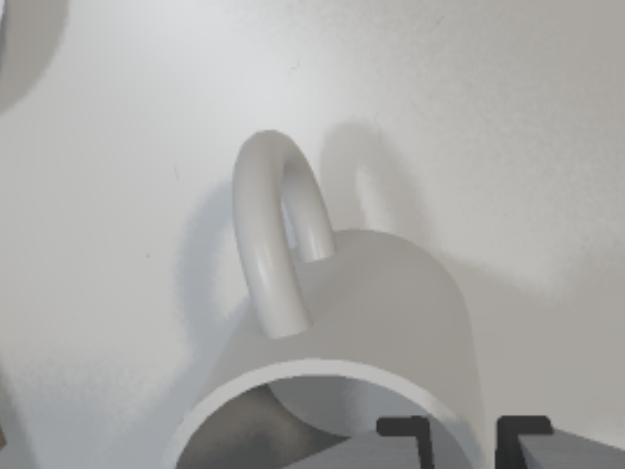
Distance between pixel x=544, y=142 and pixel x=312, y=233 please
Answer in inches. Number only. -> 2.8
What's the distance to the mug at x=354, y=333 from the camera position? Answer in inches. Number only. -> 7.1
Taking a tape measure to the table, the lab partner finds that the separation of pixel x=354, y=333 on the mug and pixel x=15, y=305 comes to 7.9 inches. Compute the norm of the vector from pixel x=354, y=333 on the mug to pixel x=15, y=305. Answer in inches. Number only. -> 7.9
